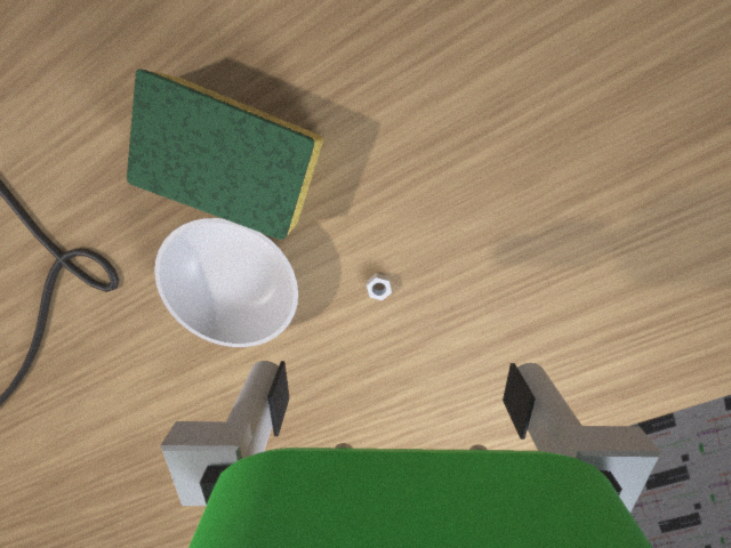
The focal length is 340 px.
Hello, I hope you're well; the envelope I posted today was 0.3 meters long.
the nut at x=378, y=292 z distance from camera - 0.248 meters
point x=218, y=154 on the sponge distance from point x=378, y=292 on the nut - 0.135 meters
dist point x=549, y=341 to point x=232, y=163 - 0.255 meters
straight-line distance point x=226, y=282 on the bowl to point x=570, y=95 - 0.251 meters
